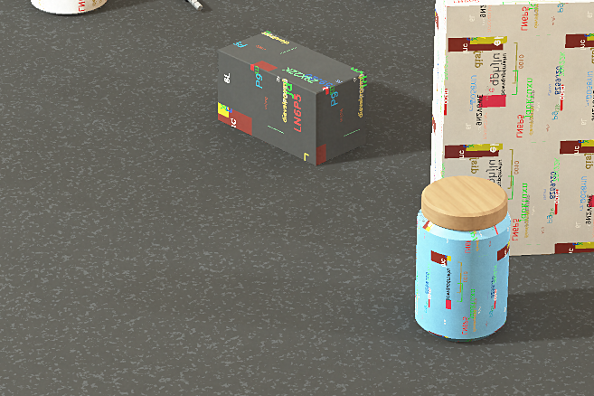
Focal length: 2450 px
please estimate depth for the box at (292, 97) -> The box at (292, 97) sits about 6.9 feet away.
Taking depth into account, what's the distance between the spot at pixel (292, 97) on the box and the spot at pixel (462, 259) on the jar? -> Somewhere around 1.1 feet.
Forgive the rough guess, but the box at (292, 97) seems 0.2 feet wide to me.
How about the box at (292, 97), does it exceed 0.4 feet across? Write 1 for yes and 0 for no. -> 0
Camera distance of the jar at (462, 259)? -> Roughly 5.9 feet.
